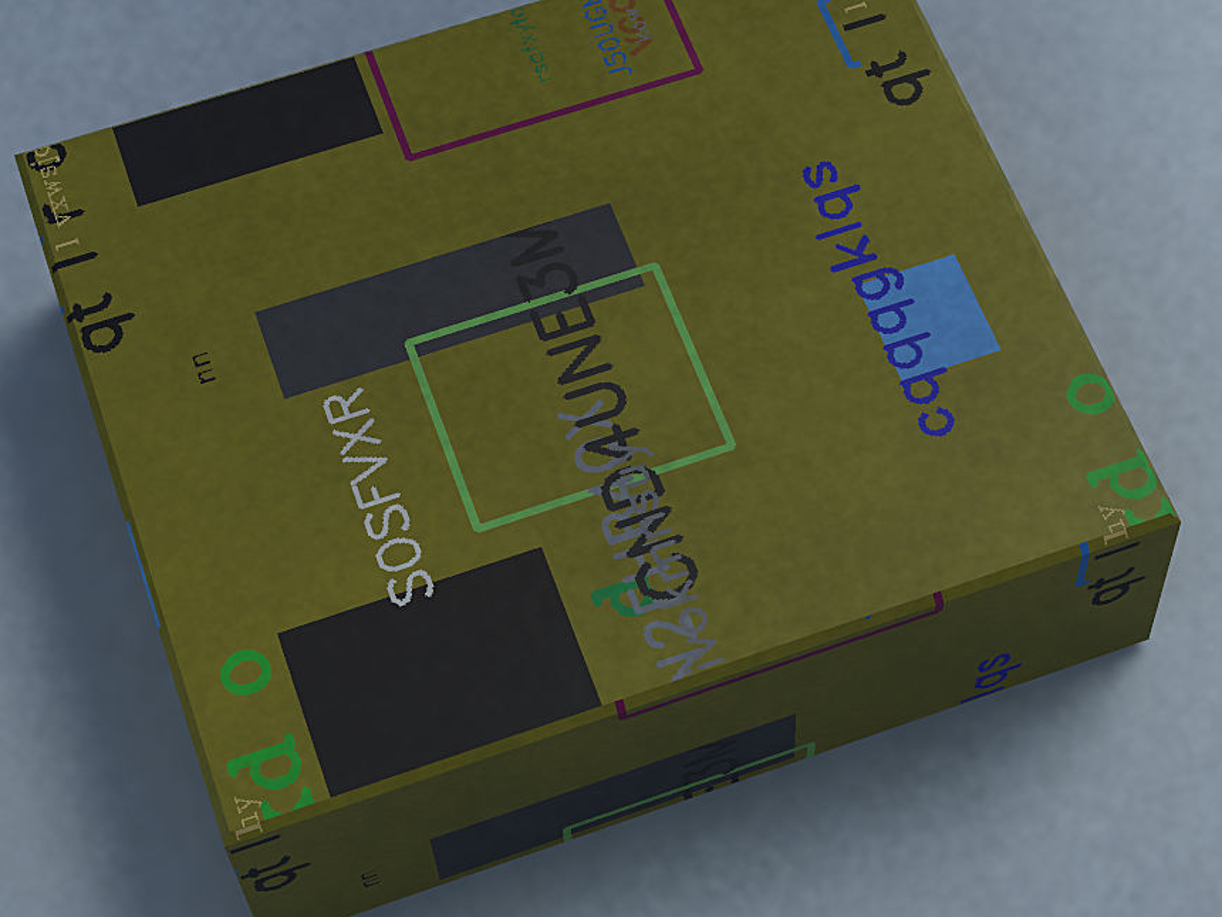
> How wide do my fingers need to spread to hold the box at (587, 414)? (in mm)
87mm
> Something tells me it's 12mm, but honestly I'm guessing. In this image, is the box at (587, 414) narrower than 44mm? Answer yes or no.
no
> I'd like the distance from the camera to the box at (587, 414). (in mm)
261mm
